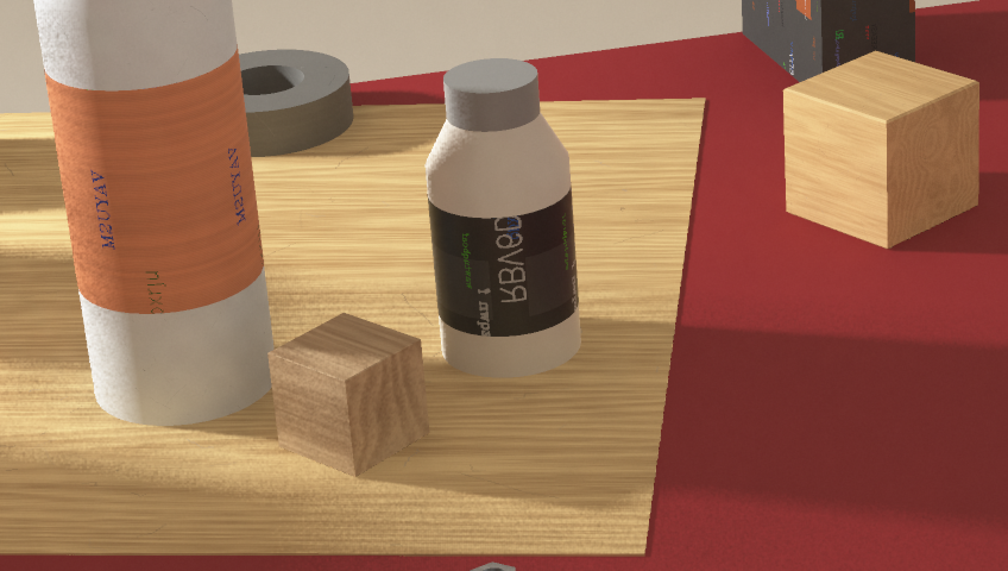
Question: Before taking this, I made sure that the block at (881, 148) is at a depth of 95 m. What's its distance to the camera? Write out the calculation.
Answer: 95 m can't be right, so I'll go by the picture.
Real size ≈ 6.9 cm
Endpoints: (785, 150), (978, 150)
Size in pixels = 978 - 785 = 193 px
Focal length ≈ 2670 px
Depth = focal length * real size / size in pixels = 2670 * 6.9 / 193 = 95.5 cm
